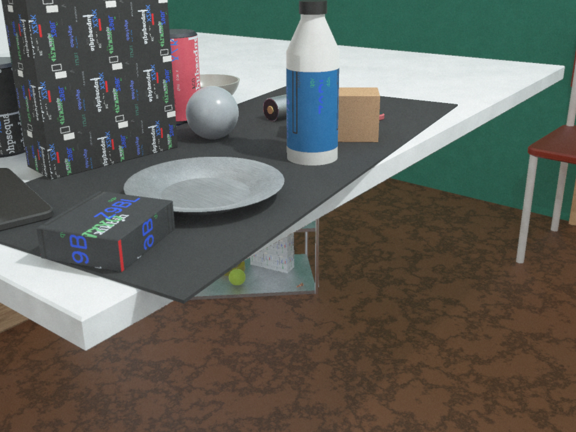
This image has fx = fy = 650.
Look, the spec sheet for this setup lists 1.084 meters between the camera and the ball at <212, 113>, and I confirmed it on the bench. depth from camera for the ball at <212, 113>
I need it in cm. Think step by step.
Depth = 108.4 cm (from the question)
No estimate is needed, so the answer is 108.4 cm.
